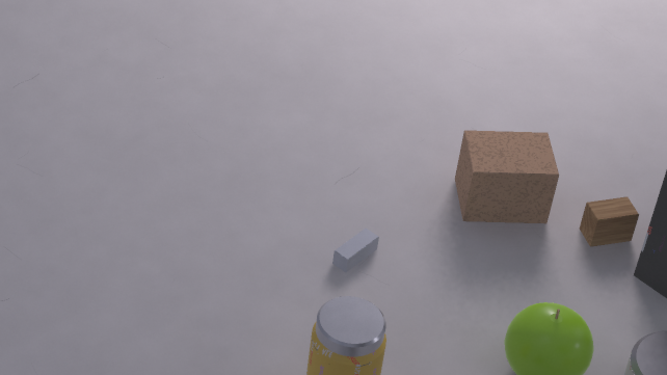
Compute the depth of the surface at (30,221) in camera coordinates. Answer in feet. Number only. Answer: 4.9
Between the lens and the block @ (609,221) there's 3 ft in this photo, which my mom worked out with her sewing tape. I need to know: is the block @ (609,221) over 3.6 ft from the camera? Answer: no
